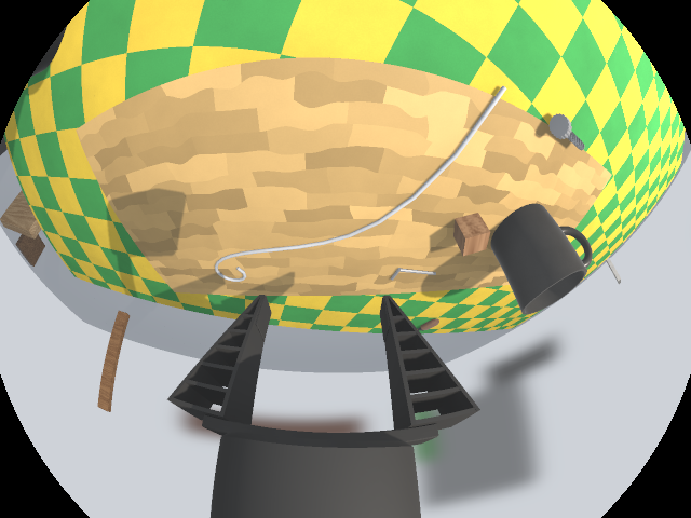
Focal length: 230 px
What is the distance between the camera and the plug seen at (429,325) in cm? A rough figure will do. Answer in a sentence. The camera is 36 centimeters from the plug seen at (429,325).
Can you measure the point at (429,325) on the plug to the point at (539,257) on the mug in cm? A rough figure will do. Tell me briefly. Estimated: 25 centimeters.
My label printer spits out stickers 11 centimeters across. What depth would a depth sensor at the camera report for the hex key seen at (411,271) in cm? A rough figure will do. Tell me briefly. 23 centimeters, roughly.
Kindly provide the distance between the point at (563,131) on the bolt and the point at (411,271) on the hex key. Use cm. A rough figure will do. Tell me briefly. 19 centimeters
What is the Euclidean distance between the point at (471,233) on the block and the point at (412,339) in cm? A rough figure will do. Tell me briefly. About 11 centimeters.
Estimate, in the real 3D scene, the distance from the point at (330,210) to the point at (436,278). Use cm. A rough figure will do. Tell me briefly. ~16 centimeters
